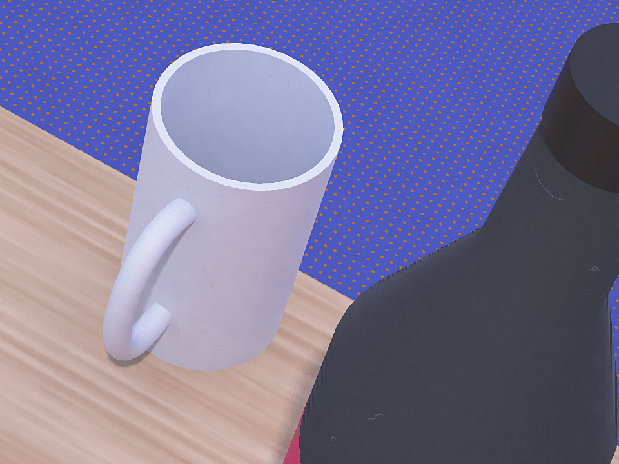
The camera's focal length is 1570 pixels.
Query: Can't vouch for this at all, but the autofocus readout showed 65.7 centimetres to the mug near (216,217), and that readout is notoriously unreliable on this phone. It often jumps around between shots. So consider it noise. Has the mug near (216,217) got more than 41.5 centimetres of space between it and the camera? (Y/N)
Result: Y
